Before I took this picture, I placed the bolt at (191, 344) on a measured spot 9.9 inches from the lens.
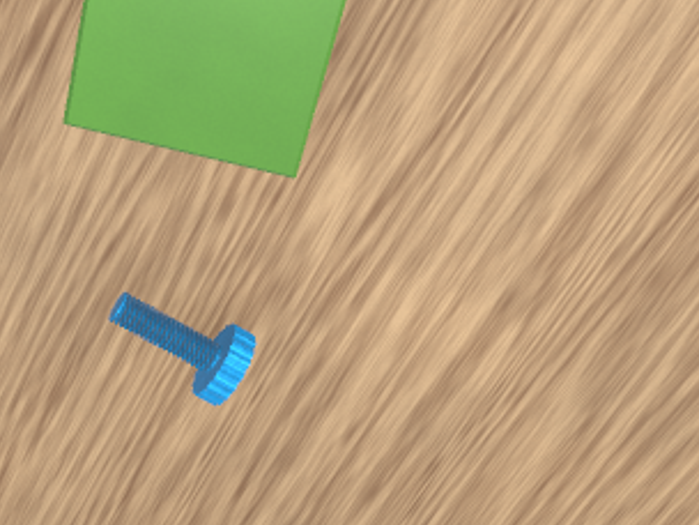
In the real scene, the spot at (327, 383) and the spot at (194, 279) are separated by 1.6 inches, point to point.
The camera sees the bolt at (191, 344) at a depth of 9.9 inches.
